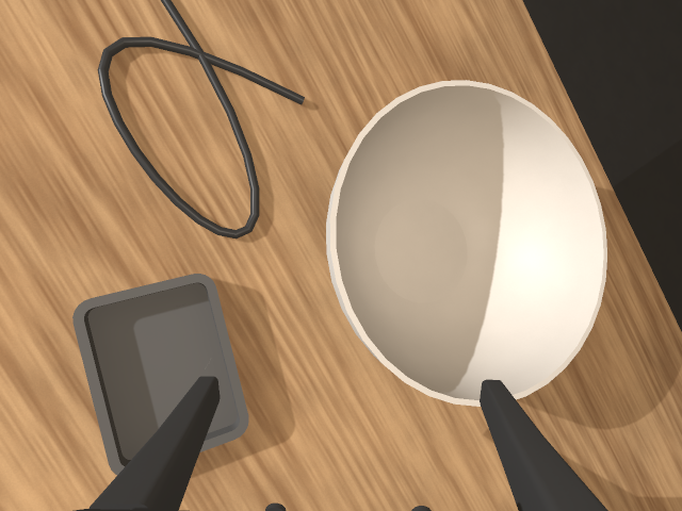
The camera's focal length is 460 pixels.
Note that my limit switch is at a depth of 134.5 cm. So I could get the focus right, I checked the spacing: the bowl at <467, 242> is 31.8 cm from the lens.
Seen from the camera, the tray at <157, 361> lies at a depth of 24.7 cm.
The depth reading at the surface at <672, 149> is 144.5 cm.
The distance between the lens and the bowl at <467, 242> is 31.8 cm.
